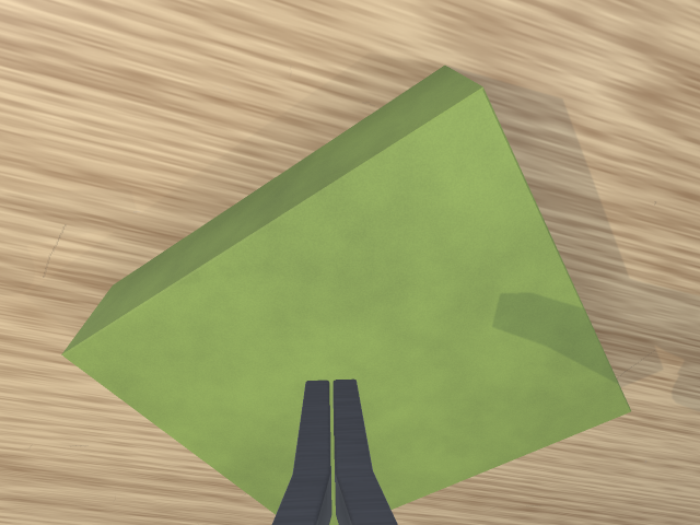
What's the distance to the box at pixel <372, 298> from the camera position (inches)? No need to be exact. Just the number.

8

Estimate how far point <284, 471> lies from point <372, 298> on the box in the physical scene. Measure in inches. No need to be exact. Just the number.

5

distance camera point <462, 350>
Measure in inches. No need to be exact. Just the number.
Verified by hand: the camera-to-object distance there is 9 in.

9

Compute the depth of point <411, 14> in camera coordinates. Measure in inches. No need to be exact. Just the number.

8

